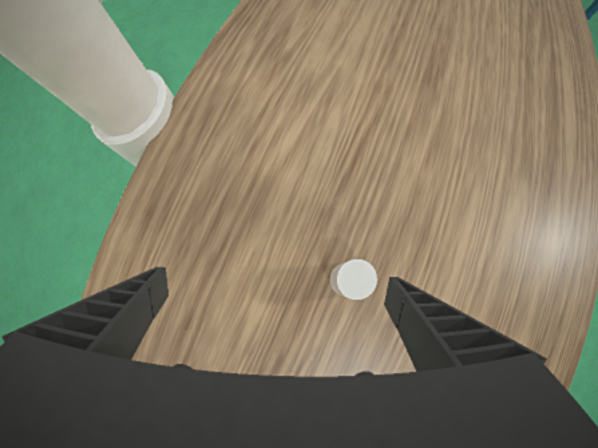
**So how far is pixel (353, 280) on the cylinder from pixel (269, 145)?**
145 mm

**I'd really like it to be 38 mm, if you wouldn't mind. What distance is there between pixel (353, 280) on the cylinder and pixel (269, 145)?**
145 mm

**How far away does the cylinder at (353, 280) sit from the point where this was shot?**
217 mm

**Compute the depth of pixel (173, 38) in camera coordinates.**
1089 mm

